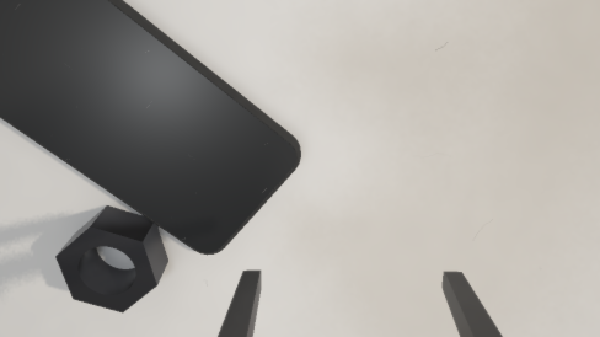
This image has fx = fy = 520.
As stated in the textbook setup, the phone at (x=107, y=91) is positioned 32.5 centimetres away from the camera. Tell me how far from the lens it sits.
That's given as 32.5 centimetres.
